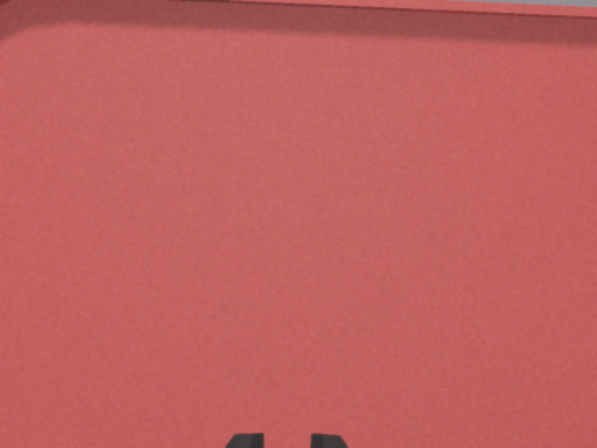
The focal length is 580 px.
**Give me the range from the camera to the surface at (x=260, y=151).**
roughly 17.2 centimetres

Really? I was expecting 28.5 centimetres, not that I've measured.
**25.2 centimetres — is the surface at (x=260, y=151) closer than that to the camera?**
yes

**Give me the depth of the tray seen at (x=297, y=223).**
roughly 17.8 centimetres

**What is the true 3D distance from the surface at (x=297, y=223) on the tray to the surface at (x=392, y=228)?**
roughly 2.9 centimetres

